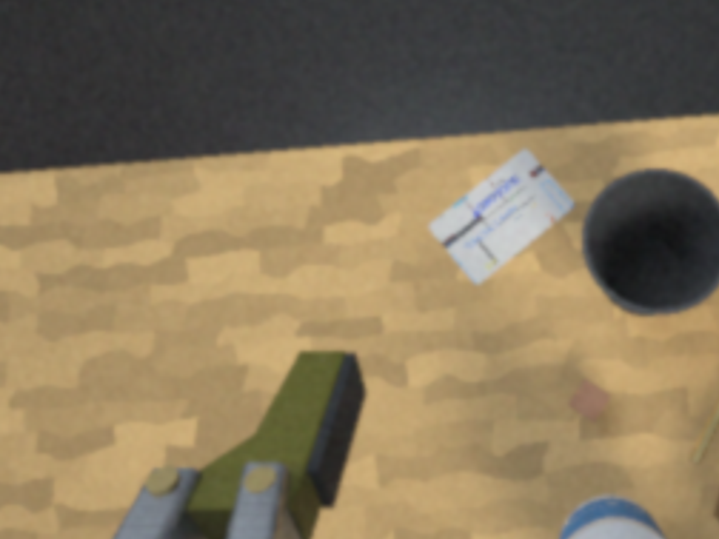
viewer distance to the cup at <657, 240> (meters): 0.4
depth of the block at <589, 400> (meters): 0.38
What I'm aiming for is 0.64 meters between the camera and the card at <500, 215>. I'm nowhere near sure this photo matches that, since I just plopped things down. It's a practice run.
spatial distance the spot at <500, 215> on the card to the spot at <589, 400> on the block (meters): 0.14
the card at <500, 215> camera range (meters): 0.44
